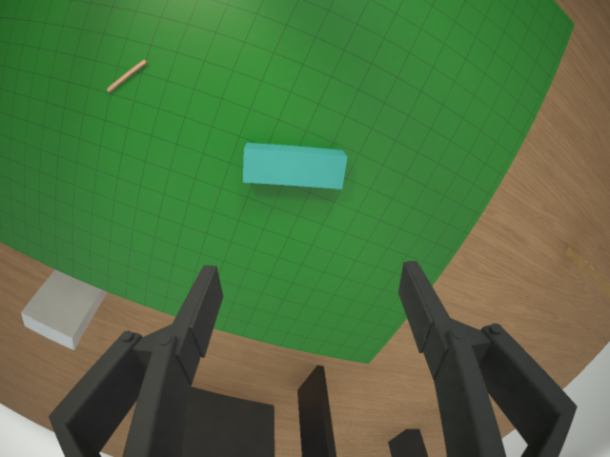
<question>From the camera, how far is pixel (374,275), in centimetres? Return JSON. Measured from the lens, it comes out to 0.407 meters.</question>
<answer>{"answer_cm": 40.7}</answer>
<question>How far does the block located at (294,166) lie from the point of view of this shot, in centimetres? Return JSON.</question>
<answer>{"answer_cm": 30.2}</answer>
